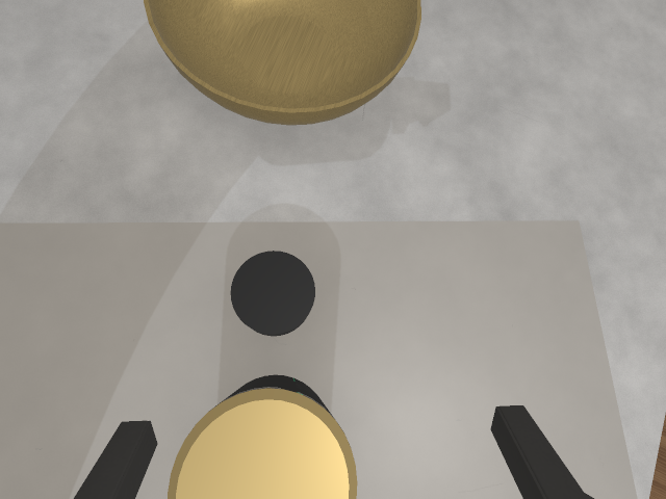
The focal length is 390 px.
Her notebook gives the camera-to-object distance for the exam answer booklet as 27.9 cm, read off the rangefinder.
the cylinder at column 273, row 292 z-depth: 24.8 cm
